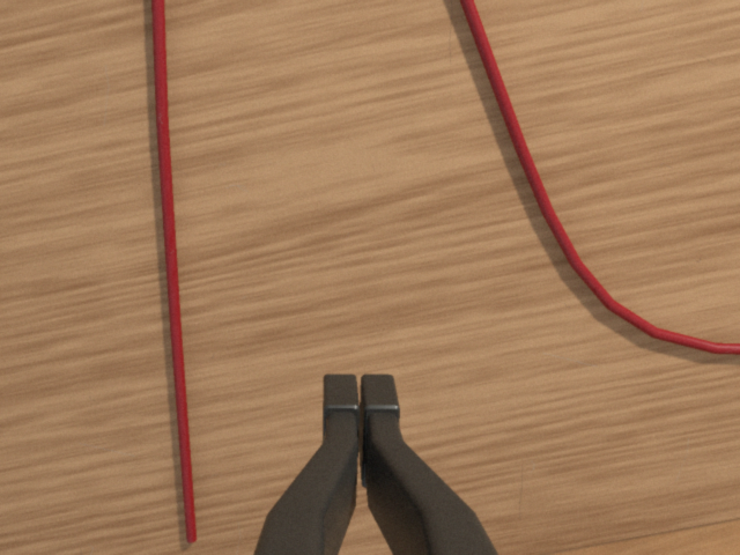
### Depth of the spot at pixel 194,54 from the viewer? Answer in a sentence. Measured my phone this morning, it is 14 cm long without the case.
Along the camera's viewing axis, the spot at pixel 194,54 is 21.3 cm out.

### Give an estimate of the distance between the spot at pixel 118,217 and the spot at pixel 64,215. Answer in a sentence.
Measured point to point, the spot at pixel 118,217 and the spot at pixel 64,215 are 1.6 cm apart.

